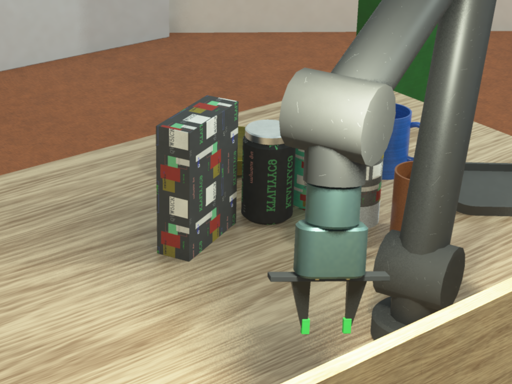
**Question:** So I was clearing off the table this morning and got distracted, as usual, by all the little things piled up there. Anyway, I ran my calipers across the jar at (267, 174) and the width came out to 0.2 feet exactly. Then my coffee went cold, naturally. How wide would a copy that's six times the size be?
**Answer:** 1.2 feet

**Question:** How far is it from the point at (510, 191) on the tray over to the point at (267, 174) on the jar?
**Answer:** 1.1 feet

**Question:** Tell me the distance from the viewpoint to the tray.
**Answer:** 4.8 feet

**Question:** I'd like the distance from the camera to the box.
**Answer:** 4 feet

